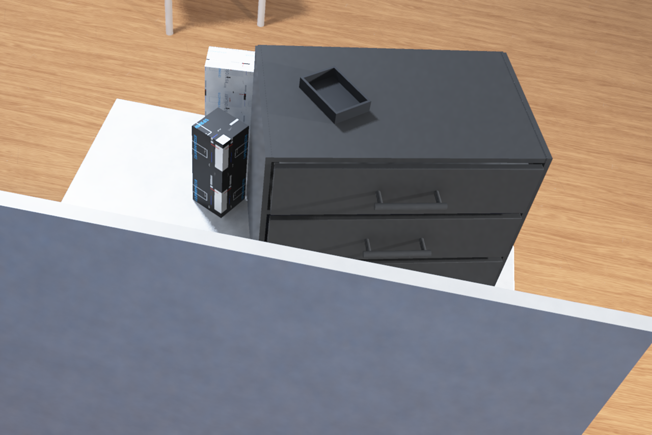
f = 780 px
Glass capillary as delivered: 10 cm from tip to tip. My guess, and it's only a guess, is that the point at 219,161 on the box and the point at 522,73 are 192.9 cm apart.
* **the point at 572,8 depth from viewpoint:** 365.1 cm
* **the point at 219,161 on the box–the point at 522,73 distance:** 216.4 cm
